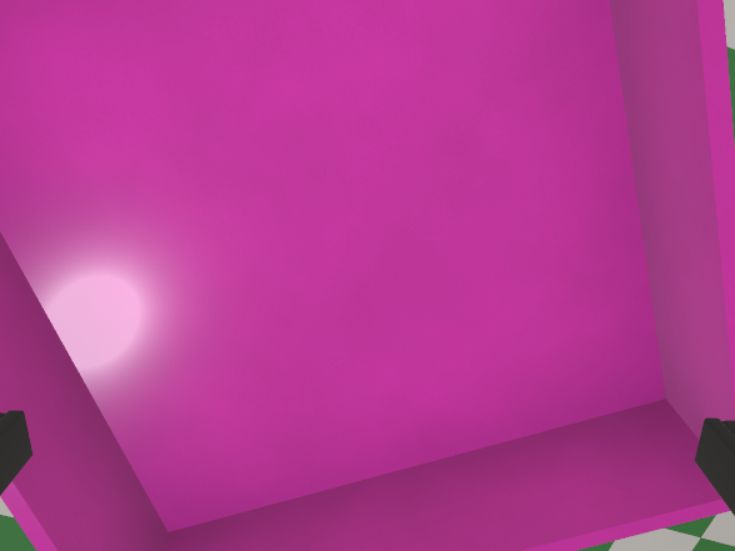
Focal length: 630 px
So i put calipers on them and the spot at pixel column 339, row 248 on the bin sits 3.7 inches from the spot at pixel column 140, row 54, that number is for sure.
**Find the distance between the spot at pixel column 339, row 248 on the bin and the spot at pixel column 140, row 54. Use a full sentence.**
The distance from the spot at pixel column 339, row 248 on the bin to the spot at pixel column 140, row 54 is 3.7 inches.

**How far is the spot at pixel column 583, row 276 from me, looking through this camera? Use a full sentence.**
The camera sees the spot at pixel column 583, row 276 at a depth of 9.6 inches.

